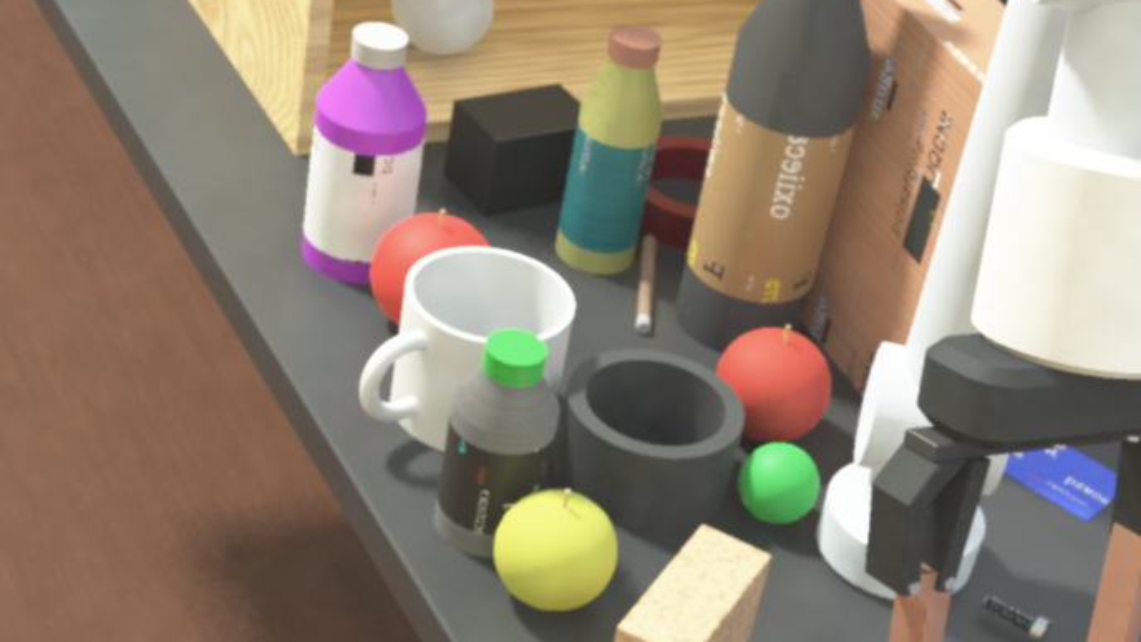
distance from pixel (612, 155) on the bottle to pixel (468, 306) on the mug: 0.5 ft
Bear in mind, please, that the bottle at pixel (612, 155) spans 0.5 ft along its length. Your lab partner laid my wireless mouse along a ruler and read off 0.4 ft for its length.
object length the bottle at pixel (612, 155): 0.5 ft
